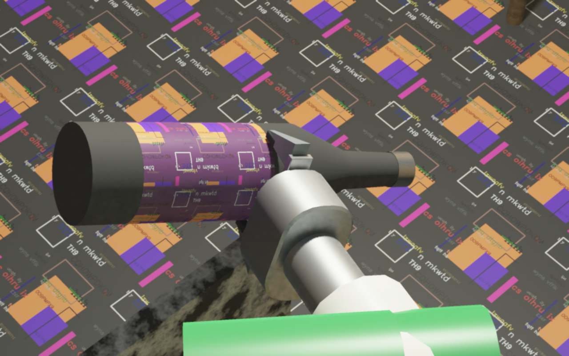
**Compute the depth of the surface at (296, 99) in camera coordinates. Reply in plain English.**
Approximately 2.241 m.

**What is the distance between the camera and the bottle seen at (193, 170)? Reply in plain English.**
It's 1.016 m away.

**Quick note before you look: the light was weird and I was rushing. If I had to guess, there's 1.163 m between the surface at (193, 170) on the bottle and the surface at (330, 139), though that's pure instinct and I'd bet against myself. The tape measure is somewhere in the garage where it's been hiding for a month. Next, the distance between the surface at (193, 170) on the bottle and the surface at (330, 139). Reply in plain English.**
Looks like 1.185 m.

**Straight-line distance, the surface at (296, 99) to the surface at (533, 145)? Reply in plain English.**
0.386 m or so.

